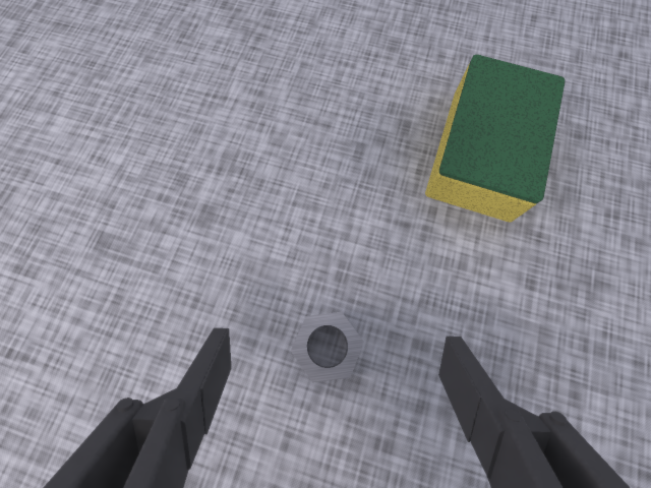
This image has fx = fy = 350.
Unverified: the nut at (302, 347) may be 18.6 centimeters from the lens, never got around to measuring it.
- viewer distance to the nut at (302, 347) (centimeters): 20.8
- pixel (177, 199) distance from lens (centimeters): 26
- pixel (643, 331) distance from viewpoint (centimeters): 22.9
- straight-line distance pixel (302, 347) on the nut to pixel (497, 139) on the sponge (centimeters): 18.3
